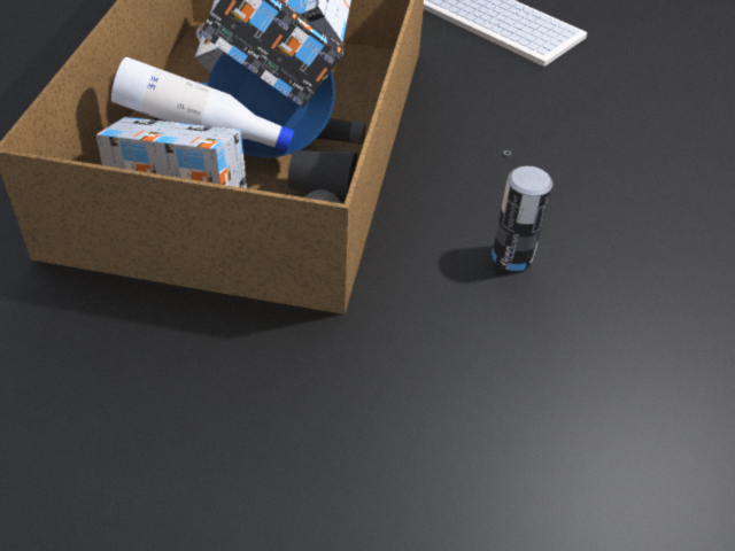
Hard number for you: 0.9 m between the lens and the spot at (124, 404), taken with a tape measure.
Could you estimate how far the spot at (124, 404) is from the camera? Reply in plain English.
The depth is 0.9 m.

